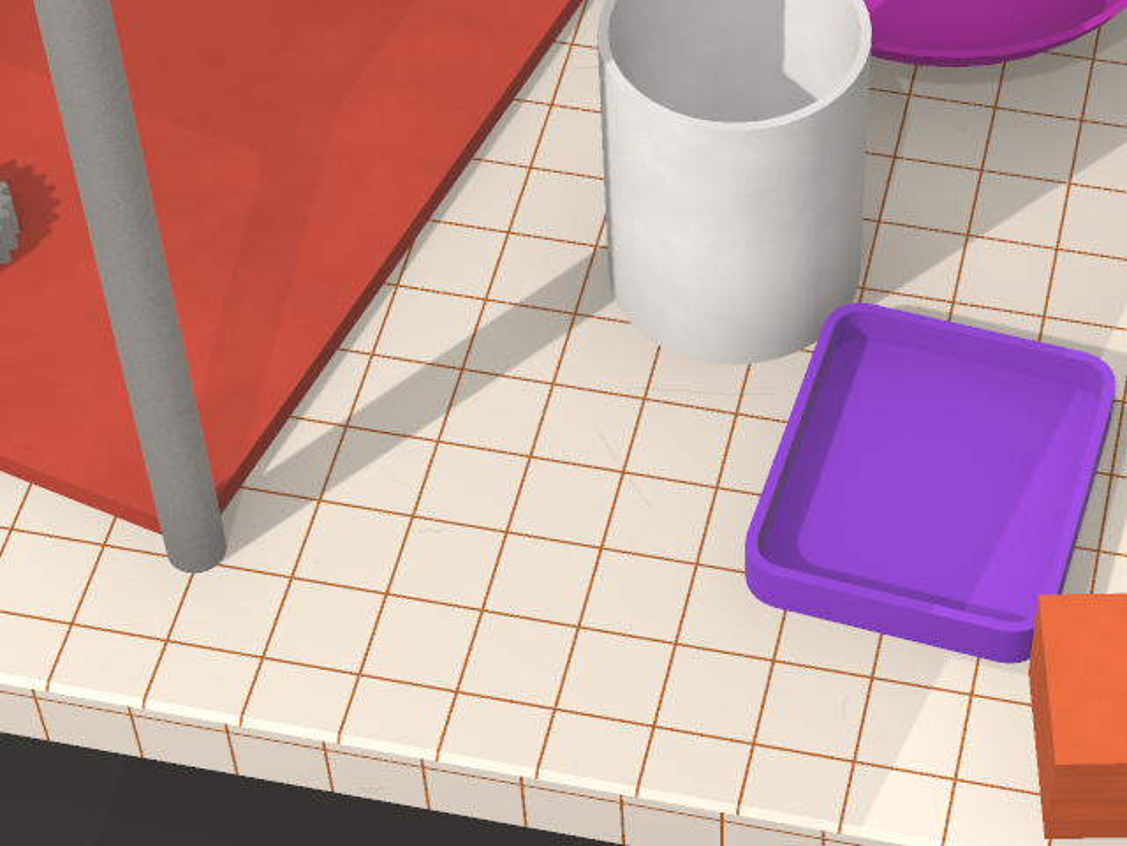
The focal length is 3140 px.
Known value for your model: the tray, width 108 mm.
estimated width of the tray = 108 mm
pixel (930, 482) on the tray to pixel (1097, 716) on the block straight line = 139 mm
